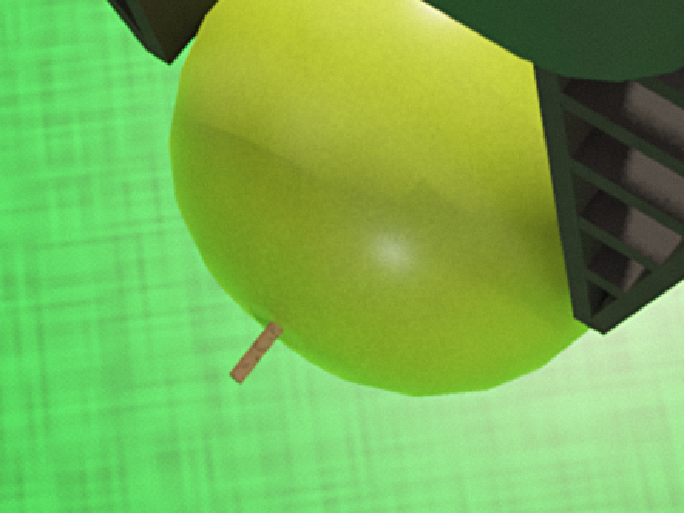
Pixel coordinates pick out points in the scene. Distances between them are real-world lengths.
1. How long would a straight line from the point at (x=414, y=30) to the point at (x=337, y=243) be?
Straight line: 0.031 m.
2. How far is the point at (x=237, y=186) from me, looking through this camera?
The point at (x=237, y=186) sits about 0.317 m away.
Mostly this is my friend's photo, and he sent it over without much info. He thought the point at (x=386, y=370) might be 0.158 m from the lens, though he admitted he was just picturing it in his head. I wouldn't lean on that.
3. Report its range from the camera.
Its depth is about 0.327 m.
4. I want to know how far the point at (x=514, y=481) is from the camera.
It's roughly 0.505 m from the lens.
